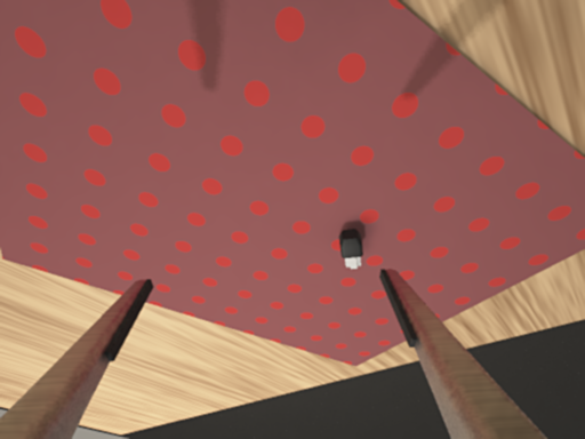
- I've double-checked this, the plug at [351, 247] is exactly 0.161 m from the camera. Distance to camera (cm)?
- The depth is 16.1 cm.
